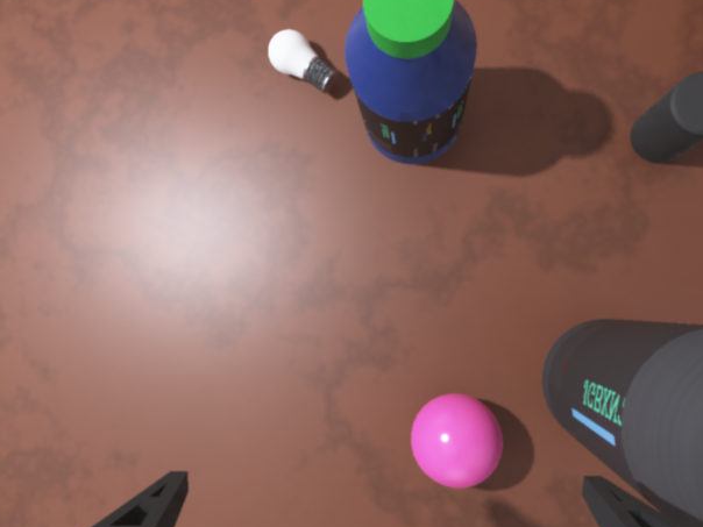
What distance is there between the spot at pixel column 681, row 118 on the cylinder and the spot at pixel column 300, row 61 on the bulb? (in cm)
18.2 cm.

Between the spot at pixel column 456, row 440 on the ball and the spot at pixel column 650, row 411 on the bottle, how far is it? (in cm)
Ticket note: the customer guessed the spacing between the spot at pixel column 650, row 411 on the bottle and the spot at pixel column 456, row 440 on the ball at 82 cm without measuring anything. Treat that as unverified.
11 cm.

